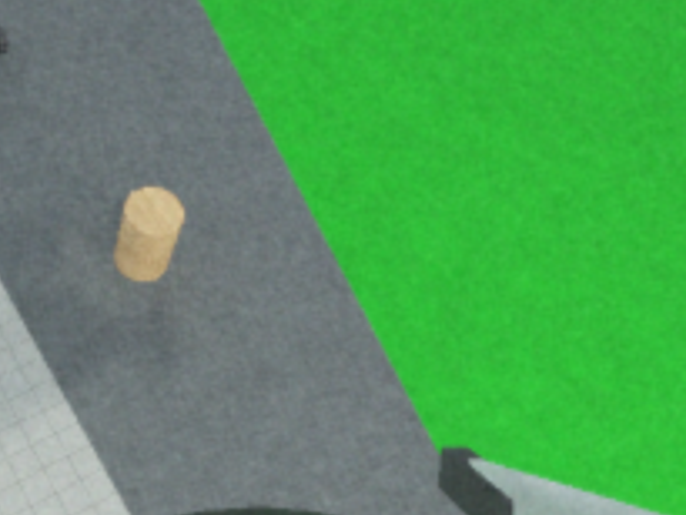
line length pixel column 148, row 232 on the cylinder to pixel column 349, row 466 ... 22 centimeters
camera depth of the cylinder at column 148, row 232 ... 48 centimeters
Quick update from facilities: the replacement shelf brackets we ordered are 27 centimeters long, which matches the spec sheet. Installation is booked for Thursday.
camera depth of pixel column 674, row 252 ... 180 centimeters
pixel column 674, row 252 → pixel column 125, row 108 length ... 146 centimeters
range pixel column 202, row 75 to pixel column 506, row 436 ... 92 centimeters
